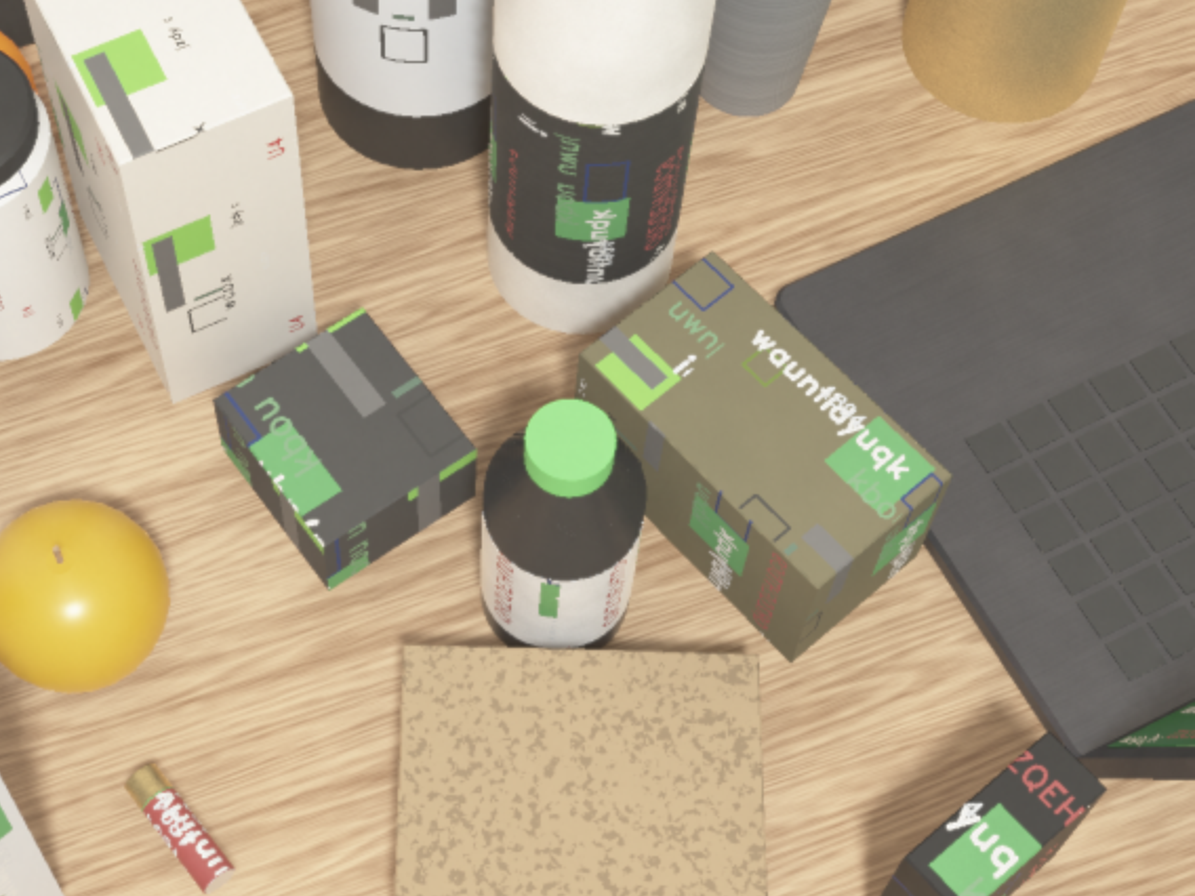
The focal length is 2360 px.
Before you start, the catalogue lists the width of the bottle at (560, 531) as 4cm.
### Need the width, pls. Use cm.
4cm

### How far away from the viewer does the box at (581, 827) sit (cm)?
approximately 61cm

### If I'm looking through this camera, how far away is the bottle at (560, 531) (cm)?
approximately 59cm

